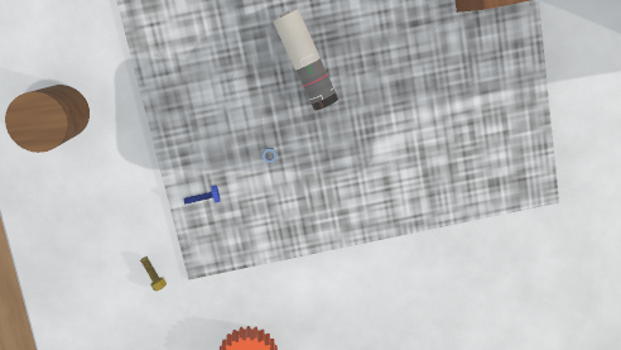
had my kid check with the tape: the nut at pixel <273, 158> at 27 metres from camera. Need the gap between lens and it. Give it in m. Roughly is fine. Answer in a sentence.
That 27 metres doesn't fit this picture. I'd estimate 0.45 metres.
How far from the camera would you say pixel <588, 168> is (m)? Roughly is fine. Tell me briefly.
Estimated at 0.48 metres.
